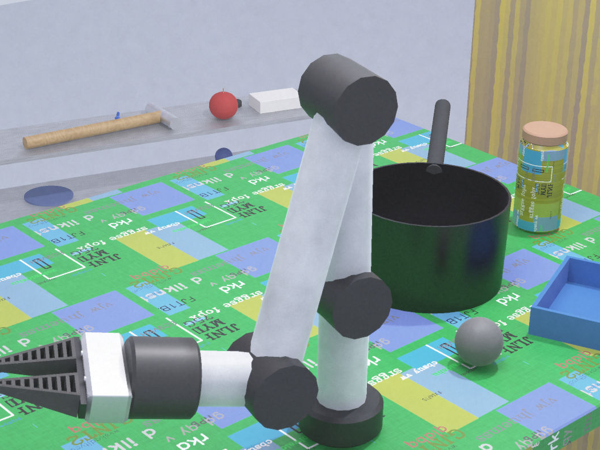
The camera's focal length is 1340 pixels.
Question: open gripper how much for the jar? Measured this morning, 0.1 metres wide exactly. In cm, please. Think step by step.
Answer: True size = 10.0 cm (your figure)
No estimate is needed, so the answer is 10.0 cm.
